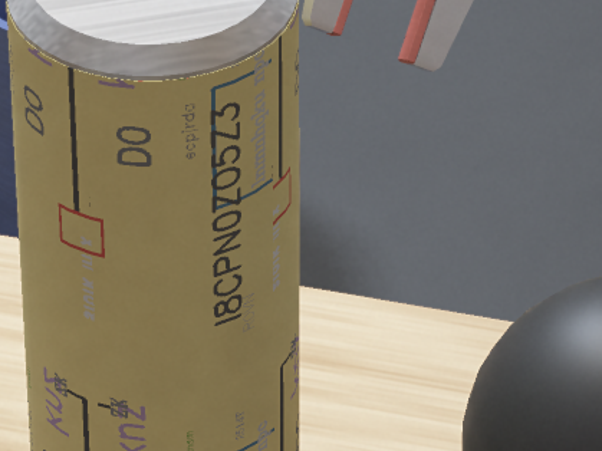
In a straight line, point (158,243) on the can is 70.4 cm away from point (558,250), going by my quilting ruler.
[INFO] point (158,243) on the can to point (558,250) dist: 70.4 cm.
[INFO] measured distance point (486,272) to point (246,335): 65.8 cm.
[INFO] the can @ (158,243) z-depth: 101.2 cm.
